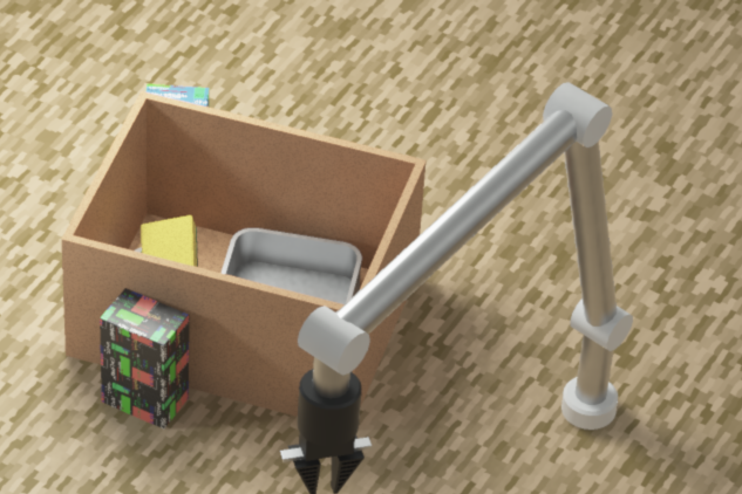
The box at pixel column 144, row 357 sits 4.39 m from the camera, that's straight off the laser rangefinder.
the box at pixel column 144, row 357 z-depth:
4.39 m
